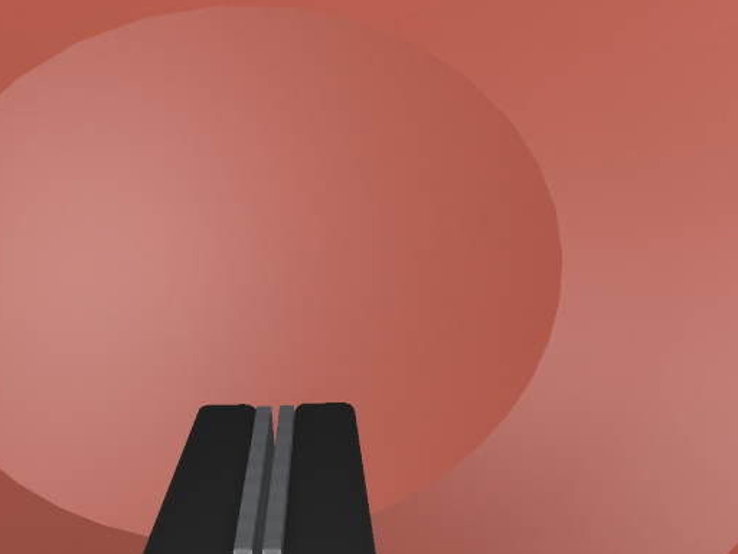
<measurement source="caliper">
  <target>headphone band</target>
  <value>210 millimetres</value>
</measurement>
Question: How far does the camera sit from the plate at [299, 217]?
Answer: roughly 85 millimetres

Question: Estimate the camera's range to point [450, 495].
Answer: roughly 115 millimetres

